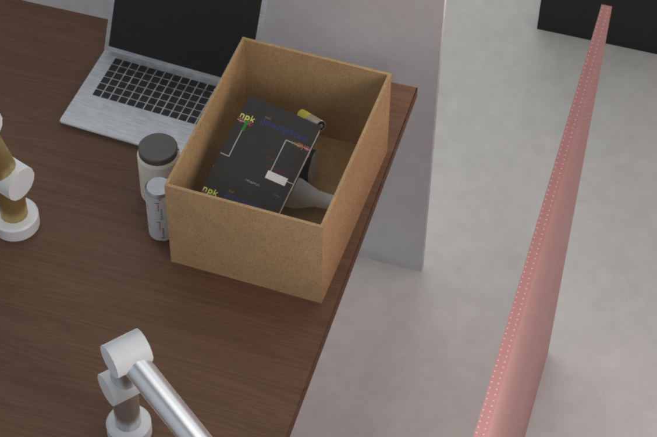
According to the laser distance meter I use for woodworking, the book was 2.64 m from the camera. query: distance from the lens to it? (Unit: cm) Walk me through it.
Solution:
Distance from the camera ≈ 264.0 cm (given)
So the depth is 264.0 cm.
